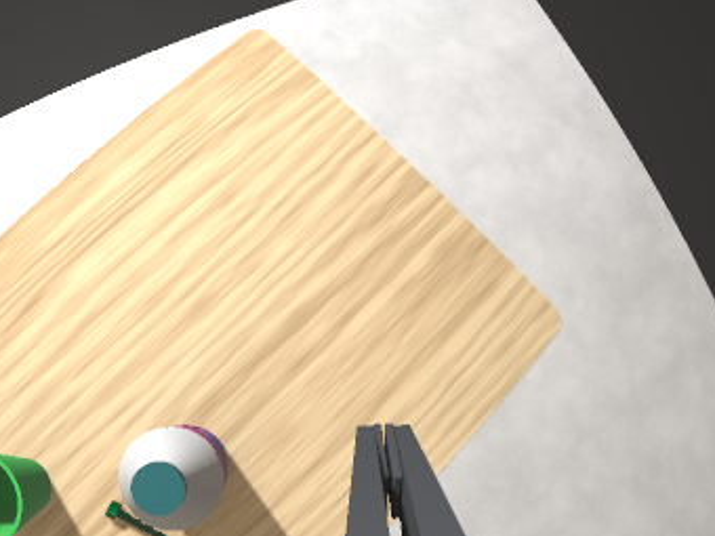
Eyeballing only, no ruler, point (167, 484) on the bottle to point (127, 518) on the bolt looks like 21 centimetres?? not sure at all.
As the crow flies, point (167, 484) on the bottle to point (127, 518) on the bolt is 19 centimetres.
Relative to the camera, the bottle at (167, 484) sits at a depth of 31 centimetres.
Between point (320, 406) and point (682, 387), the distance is 37 centimetres.
